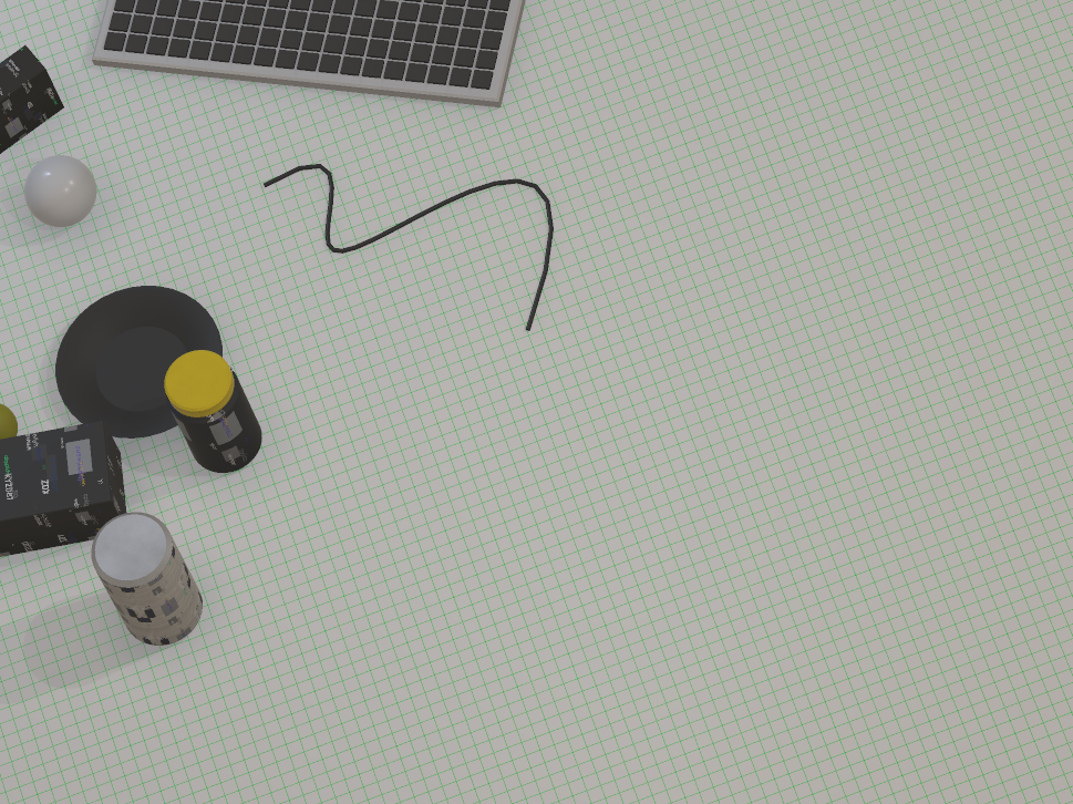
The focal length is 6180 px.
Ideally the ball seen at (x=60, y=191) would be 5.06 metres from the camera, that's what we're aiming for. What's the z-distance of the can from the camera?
4.9 metres
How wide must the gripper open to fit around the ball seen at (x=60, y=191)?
0.06 metres
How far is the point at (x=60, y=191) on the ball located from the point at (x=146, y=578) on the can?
0.41 metres
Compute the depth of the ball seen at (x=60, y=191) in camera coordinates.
5.14 metres
